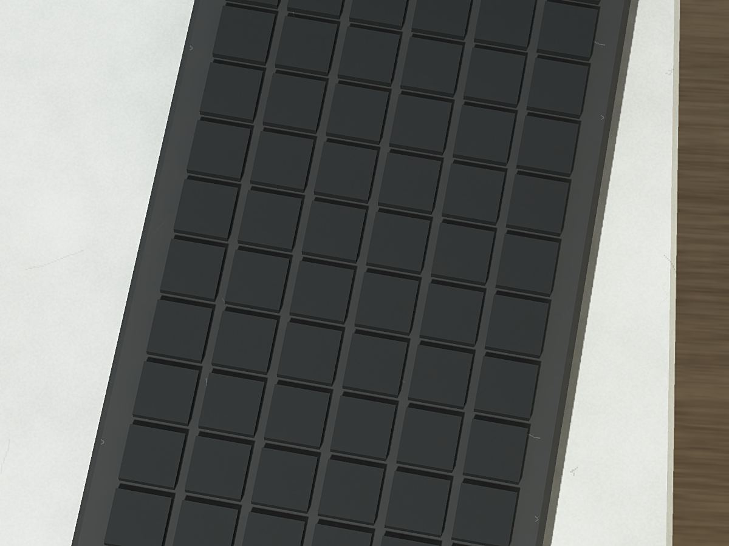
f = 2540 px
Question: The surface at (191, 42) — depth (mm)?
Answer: approximately 761 mm

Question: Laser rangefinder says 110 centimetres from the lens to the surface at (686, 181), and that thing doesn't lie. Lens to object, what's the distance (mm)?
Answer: 1100 mm

